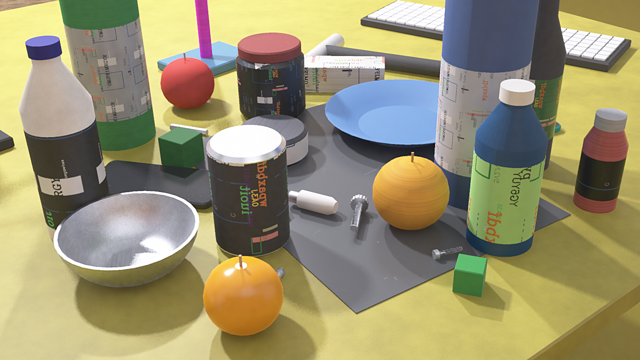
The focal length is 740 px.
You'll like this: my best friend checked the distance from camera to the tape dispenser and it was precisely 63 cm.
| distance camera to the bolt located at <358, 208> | 76 cm |
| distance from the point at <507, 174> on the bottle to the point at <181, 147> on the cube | 37.6 cm |
